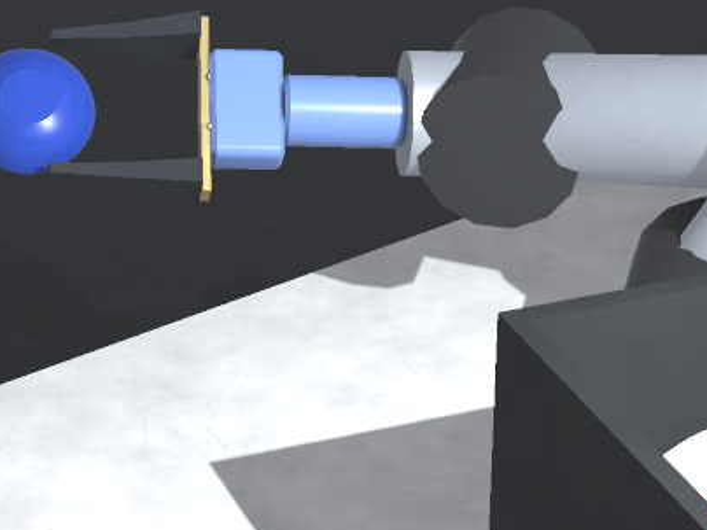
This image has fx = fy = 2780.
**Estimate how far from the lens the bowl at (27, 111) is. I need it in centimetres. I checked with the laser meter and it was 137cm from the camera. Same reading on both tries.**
137cm

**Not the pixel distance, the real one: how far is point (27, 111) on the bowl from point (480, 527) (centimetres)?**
30cm

